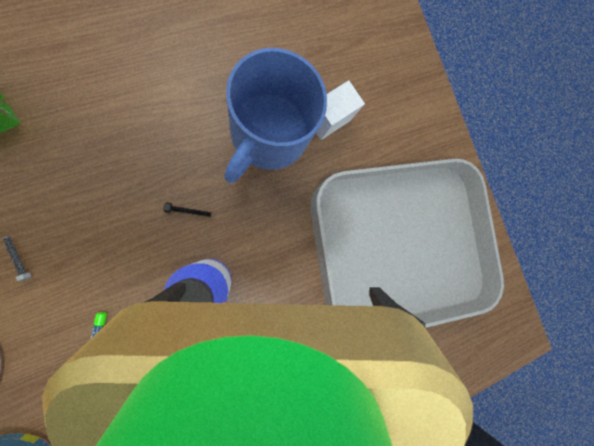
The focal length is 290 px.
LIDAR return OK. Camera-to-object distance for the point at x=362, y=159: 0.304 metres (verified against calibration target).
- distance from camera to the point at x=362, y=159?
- The answer is 0.304 metres.
